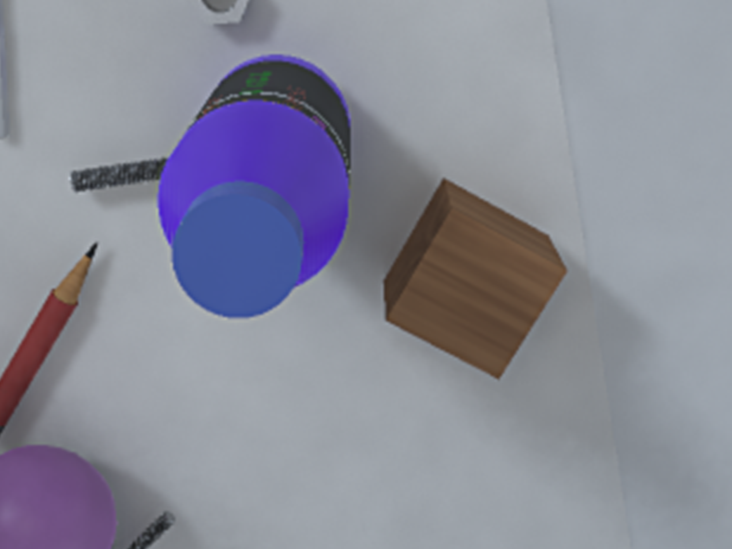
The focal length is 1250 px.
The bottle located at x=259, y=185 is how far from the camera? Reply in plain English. Approximately 29.8 centimeters.
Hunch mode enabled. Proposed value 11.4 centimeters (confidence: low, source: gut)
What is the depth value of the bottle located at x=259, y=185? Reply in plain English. It's about 29.8 centimeters away.
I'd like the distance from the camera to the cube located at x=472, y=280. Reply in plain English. Approximately 41.4 centimeters.
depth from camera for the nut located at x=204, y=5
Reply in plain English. The camera is 42.1 centimeters from the nut located at x=204, y=5.
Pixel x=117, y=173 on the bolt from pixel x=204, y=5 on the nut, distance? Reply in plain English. My estimate is 6.5 centimeters.
